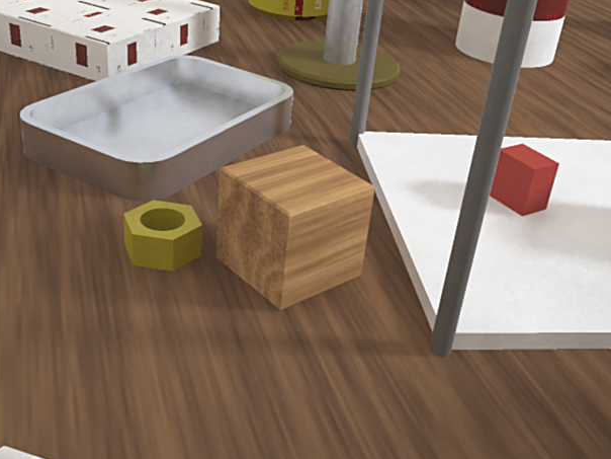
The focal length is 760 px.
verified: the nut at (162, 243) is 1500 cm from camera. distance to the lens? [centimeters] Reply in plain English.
About 34 cm, going by the photo. Is 1500 cm a typo?
